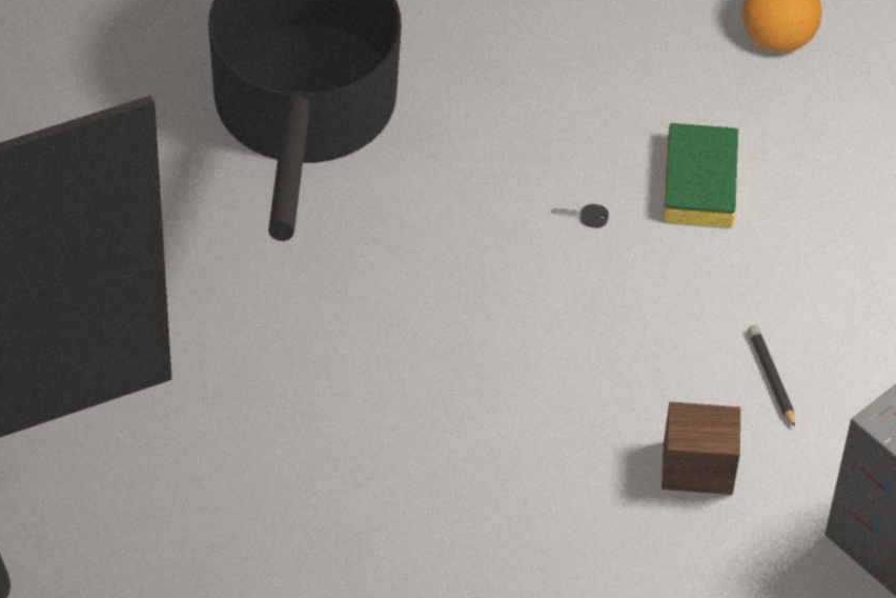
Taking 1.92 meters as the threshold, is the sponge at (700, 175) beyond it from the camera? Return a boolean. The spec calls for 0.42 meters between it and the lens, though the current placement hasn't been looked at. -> true
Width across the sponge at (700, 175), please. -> 0.06 meters
